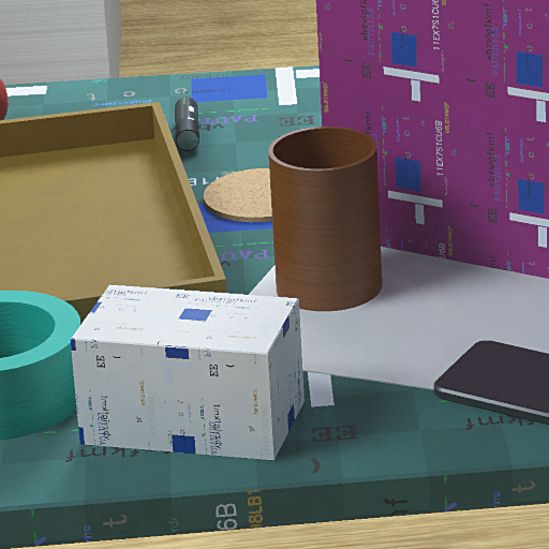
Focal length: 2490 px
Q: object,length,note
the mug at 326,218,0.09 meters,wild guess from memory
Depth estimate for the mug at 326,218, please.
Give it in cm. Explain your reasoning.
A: Physical size ≈ 12.6 cm
Opposite edges: (321, 126), (329, 310)
Size in the image = √((329 − 321)² + (310 − 126)²) = 184 px
Depth = focal length × physical size / size in the image = 2490 × 12.6 / 184 = 170.5 cm
